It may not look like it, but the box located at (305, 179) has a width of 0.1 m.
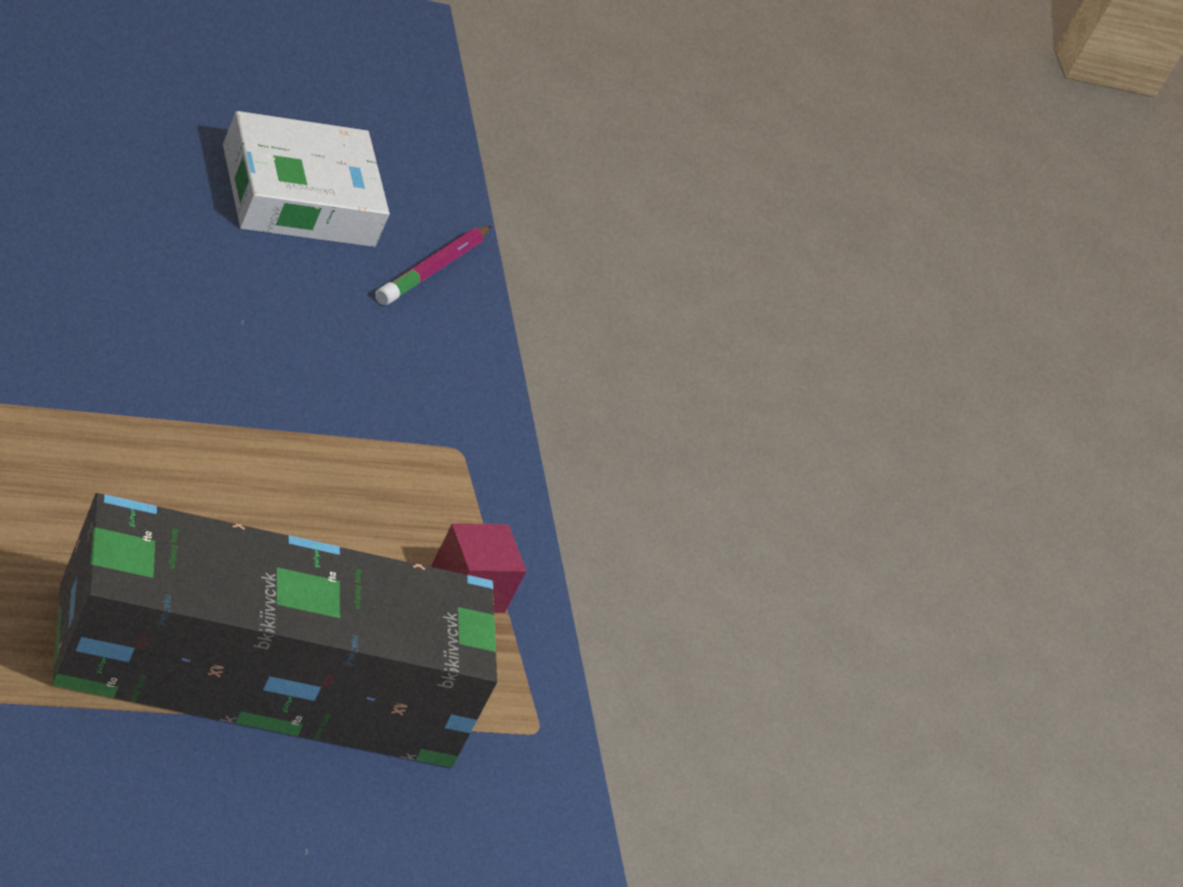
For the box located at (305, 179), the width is 0.1 m.
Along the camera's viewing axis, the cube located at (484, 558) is 1.97 m out.
